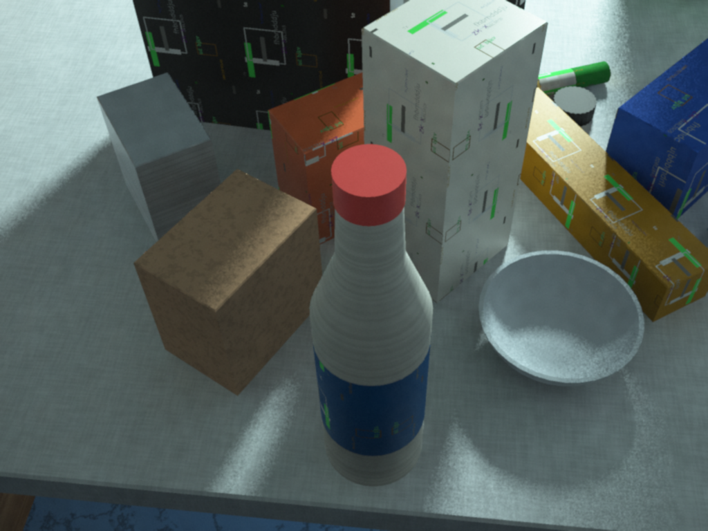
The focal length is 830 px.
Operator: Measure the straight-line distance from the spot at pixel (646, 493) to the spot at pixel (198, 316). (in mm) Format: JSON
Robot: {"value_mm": 281}
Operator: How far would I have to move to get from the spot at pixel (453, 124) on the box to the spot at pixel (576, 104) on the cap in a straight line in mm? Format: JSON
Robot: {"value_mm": 272}
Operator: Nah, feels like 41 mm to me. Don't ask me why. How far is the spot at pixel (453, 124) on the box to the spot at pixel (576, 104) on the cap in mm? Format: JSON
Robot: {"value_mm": 272}
